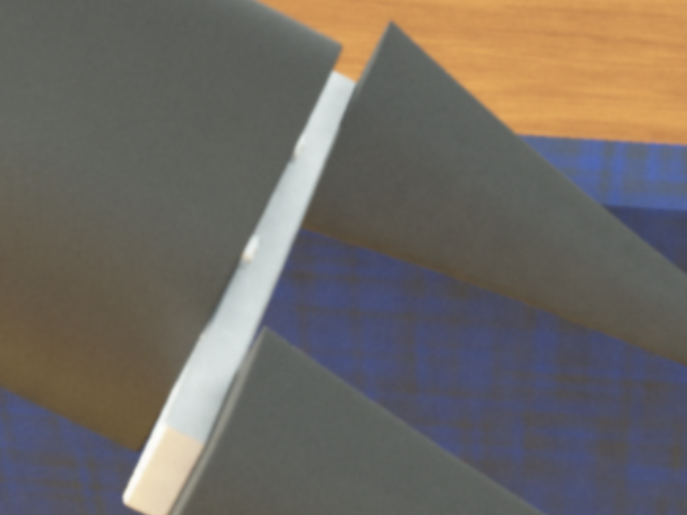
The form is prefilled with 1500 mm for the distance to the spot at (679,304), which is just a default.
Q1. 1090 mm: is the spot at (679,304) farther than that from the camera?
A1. nope

